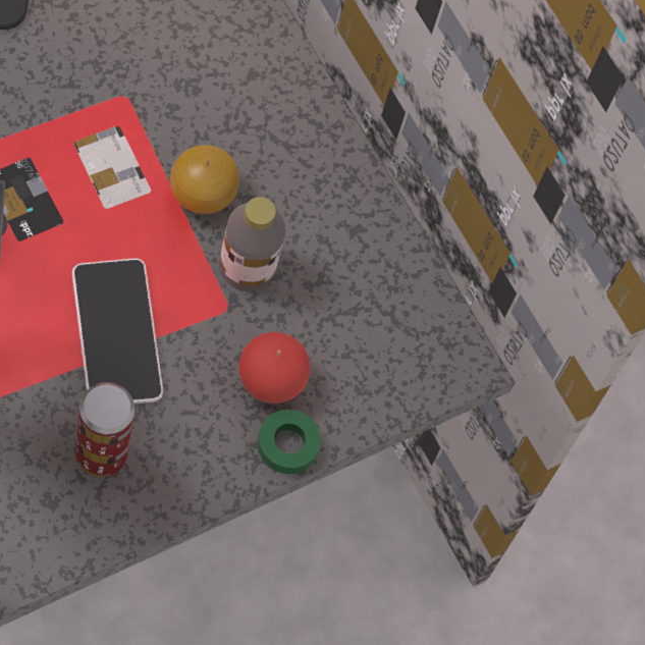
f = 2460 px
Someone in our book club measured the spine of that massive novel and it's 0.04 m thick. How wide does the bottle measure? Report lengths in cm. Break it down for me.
Distance from the camera ~ 247.5 cm
Endpoints: (224, 237), (280, 251)
Span in pixels = sqrt((280 - 224)**2 + (251 - 237)**2) = 58 px
Actual span = distance from the camera * span in pixels / focal length = 247.5 * 58 / 2460 = 5.8 cm
